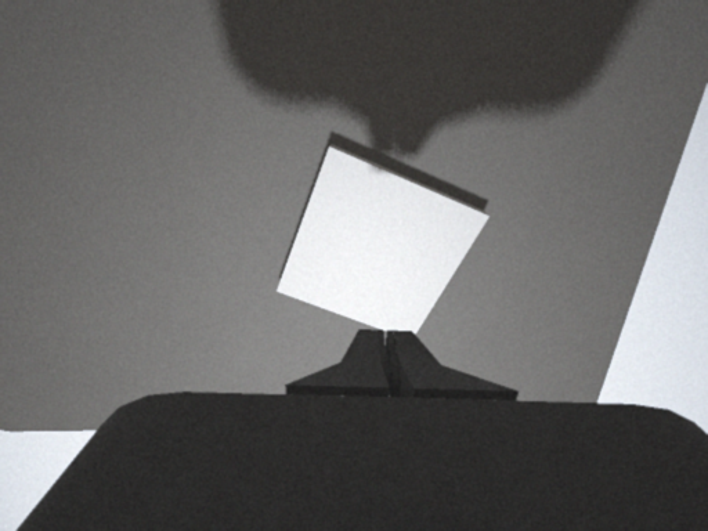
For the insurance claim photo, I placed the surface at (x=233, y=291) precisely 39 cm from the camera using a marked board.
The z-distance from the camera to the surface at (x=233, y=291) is 39 cm.
